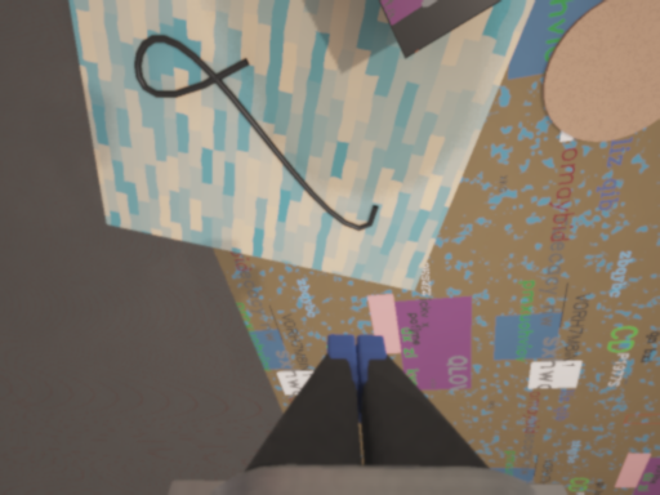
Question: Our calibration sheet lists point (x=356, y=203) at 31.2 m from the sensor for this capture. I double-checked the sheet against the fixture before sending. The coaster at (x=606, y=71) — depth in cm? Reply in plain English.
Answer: Its depth is about 24.1 centimeters.

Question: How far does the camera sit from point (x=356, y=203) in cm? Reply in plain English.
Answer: I think there's been a mix-up: it looks like 31.2 centimeters, not 31.2 m.

